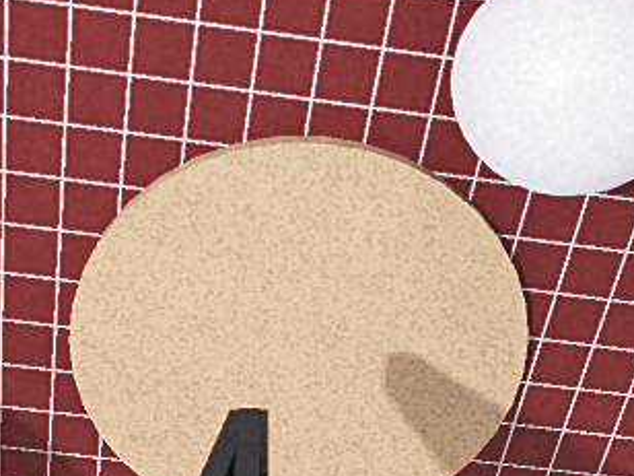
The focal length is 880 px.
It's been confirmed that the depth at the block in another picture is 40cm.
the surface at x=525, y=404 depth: 20cm.
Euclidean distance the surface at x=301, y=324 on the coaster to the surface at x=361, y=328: 1.2cm.
